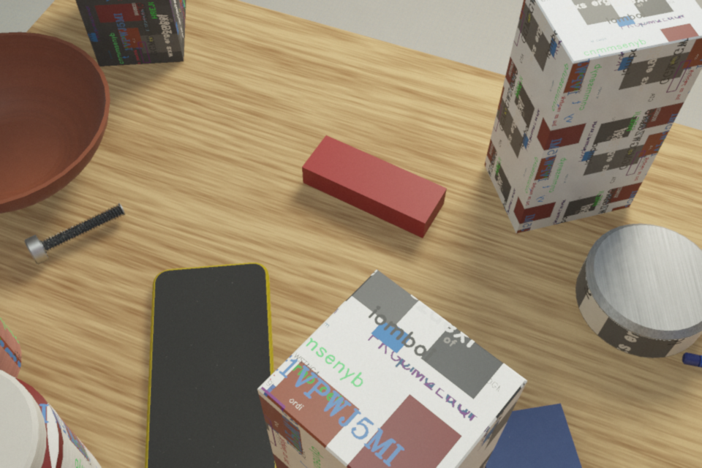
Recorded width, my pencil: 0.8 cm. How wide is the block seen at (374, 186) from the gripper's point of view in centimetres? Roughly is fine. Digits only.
4

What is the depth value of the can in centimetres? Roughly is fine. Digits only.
49

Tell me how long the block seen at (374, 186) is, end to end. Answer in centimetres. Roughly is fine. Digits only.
10

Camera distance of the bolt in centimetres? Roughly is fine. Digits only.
54

